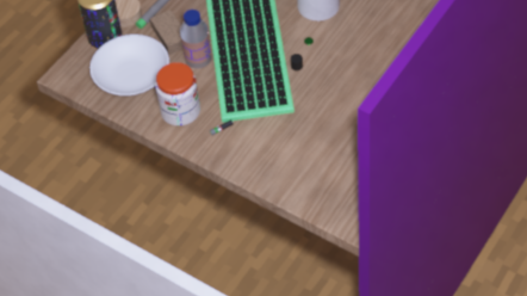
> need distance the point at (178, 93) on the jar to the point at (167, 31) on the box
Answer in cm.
22
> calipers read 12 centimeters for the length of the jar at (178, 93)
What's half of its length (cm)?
6
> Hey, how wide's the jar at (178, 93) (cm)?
7
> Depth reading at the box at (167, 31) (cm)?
255
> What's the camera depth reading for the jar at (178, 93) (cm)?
236
